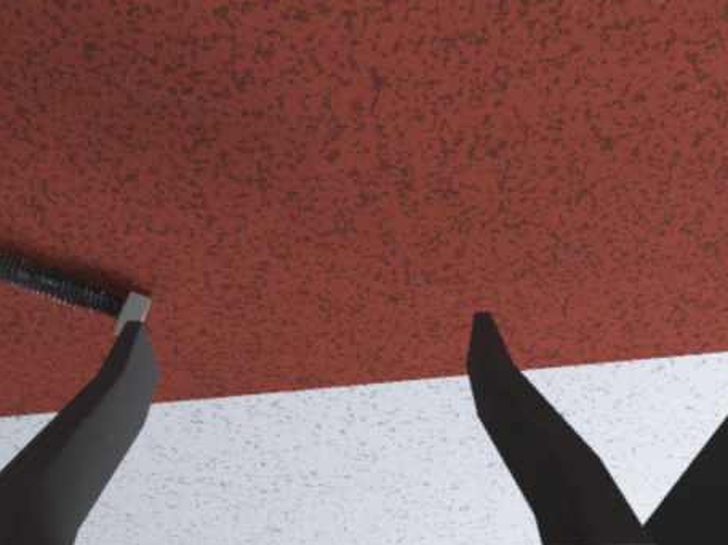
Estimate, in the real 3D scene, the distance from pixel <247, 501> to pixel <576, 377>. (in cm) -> 17.1 cm
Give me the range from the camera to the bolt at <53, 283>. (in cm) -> 18.6 cm
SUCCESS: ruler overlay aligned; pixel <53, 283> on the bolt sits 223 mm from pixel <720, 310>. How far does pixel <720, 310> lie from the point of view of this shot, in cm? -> 20.5 cm
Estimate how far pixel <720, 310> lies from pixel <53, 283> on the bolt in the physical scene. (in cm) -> 22.3 cm
